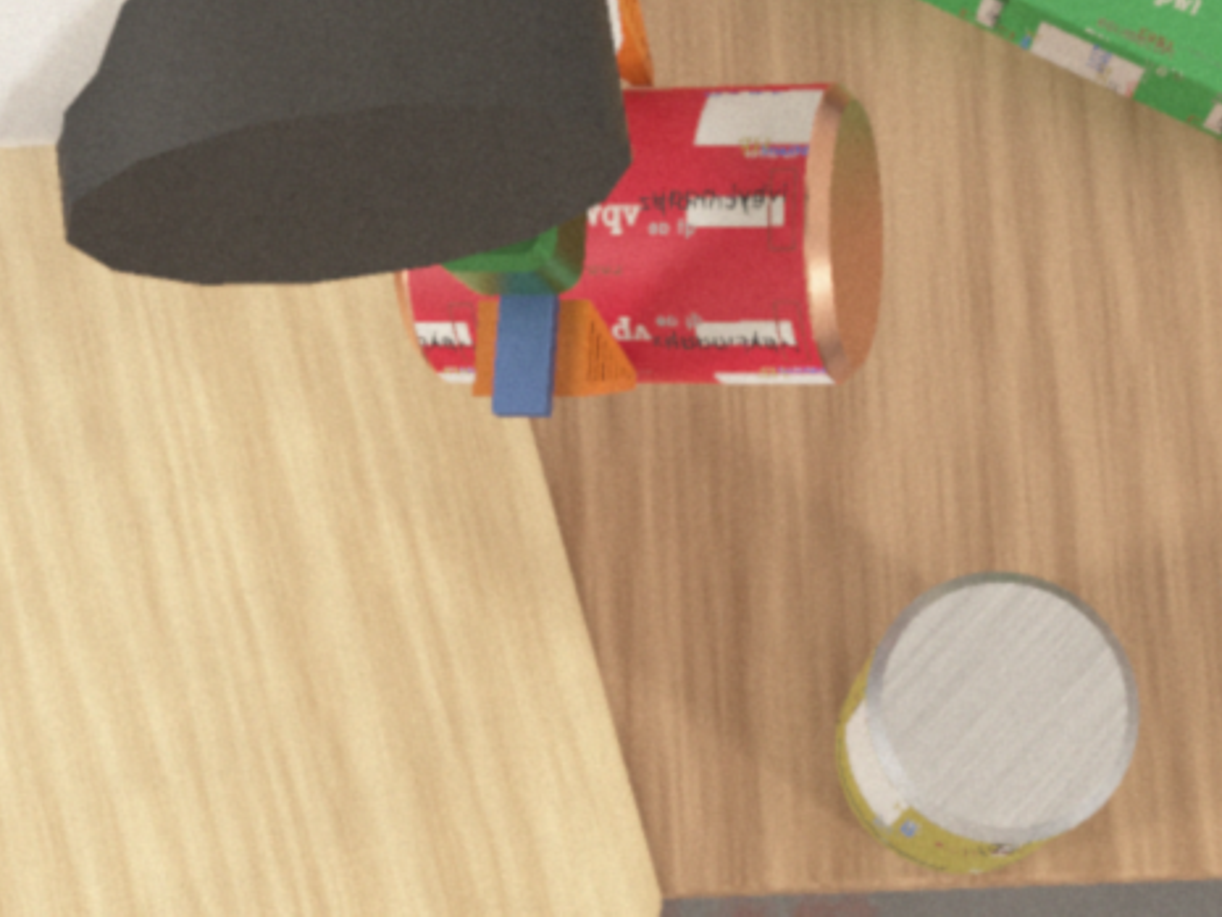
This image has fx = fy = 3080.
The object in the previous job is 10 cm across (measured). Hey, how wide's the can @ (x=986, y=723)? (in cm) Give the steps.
Depth ~ 83.0 cm
Opposite edges: (910, 604), (1055, 836)
Size in the image = sqrt((1055 - 910)**2 + (836 - 604)**2) = 274 px
True size = depth * size in the image / focal length = 83.0 * 274 / 3080 = 7.4 cm
